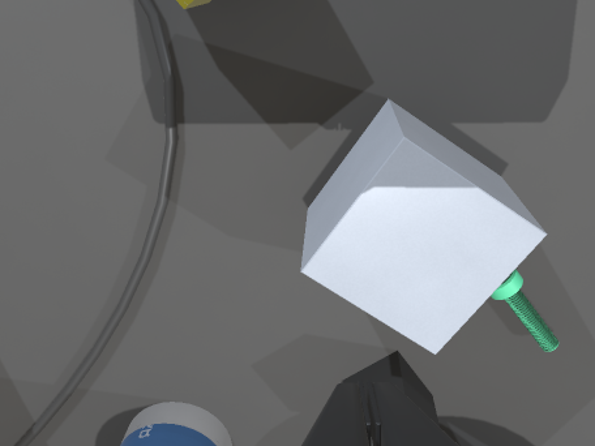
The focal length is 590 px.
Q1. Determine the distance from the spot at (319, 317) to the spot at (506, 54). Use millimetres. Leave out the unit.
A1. 138

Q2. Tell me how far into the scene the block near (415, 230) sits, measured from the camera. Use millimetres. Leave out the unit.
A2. 190

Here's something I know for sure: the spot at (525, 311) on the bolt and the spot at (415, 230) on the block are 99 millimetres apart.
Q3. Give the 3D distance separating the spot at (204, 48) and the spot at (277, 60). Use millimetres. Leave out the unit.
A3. 31

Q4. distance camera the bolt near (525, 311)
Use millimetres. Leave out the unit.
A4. 271

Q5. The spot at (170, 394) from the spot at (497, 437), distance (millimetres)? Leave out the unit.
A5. 174

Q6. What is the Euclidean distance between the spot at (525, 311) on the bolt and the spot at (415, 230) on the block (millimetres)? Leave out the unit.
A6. 99

